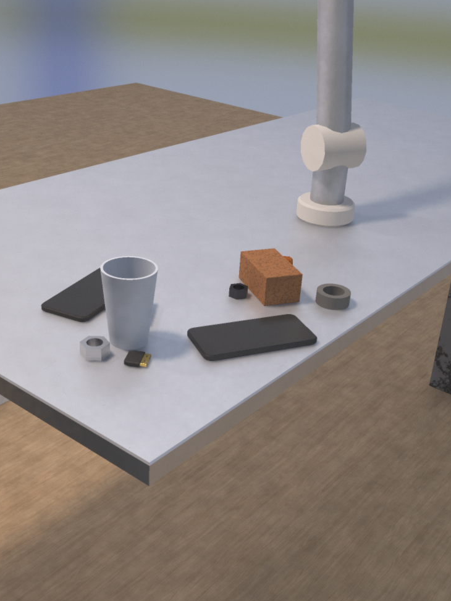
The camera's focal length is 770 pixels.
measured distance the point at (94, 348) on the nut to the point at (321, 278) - 16.4 inches
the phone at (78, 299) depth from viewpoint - 42.3 inches
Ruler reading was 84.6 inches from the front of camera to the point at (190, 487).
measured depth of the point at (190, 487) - 84.6 inches
